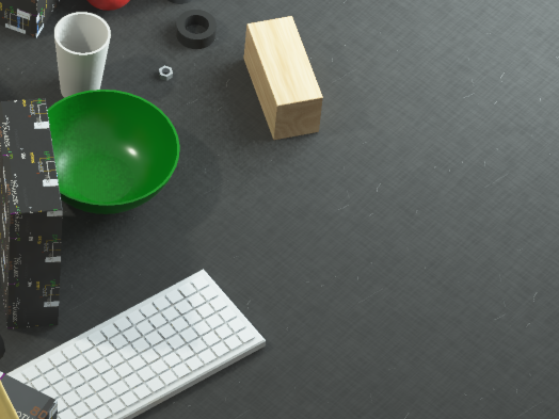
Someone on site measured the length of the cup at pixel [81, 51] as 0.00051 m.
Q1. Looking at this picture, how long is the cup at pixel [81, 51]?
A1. I think there's been a mix-up: it looks like 0.1 m, not 0.00051 m.

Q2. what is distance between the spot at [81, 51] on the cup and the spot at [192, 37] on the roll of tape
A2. 0.15 m

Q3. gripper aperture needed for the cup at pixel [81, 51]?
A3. 0.06 m

